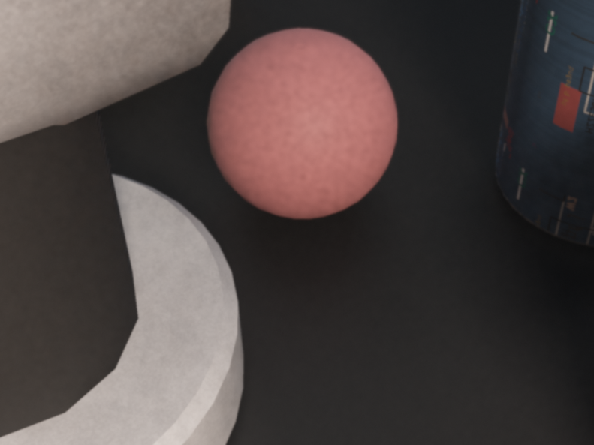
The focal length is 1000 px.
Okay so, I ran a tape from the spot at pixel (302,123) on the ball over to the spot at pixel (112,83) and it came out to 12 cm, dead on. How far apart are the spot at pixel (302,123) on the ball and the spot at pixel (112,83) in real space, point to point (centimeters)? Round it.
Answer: 12 cm.
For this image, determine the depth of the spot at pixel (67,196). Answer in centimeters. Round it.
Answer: 23 cm.
